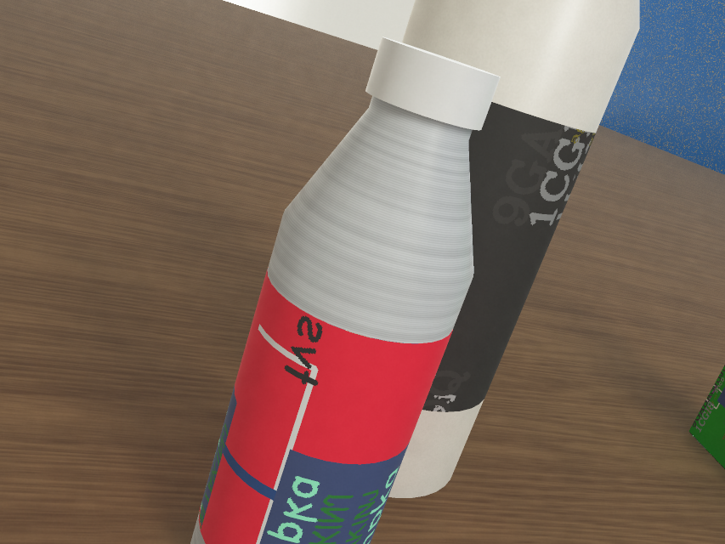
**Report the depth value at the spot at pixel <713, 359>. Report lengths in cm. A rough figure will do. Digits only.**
55

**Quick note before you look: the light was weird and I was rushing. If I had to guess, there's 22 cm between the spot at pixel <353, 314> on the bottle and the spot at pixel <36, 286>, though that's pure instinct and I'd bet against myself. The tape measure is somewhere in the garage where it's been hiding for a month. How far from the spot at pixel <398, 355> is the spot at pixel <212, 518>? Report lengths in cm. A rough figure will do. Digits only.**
7

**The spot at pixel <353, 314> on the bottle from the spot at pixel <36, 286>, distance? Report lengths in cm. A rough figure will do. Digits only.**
23

